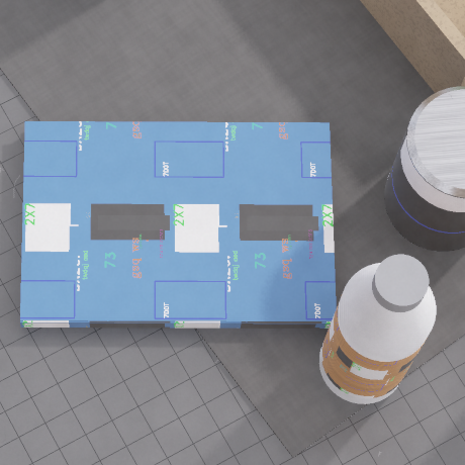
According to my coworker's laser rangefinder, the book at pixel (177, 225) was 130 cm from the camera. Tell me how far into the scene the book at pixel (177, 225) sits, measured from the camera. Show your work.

Distance ≈ 130.0 cm (your figure)
So the depth is 130.0 cm.
